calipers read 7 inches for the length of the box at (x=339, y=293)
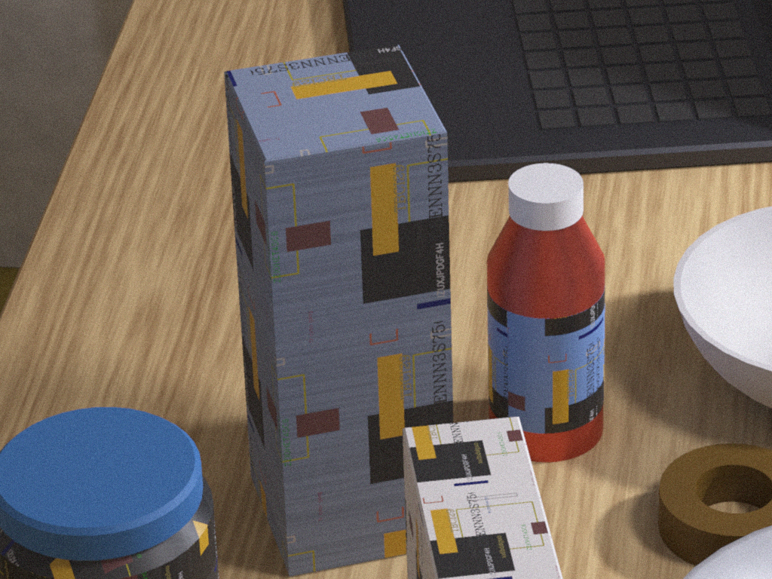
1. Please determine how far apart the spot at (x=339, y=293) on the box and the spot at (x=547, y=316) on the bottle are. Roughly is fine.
around 4 inches
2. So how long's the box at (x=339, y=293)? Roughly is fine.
7 inches
